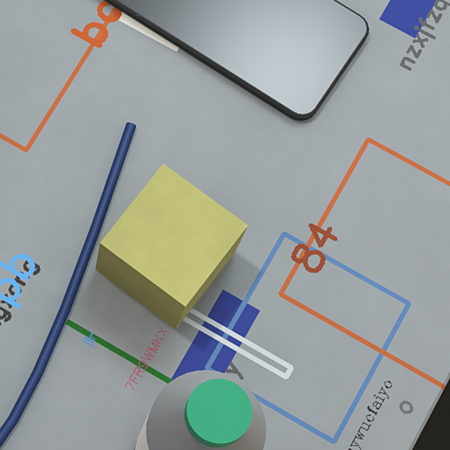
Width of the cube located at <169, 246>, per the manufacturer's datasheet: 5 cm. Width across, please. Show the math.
Real span: about 5.0 cm (your figure)
There's nothing to calculate: the width is 5.0 cm.
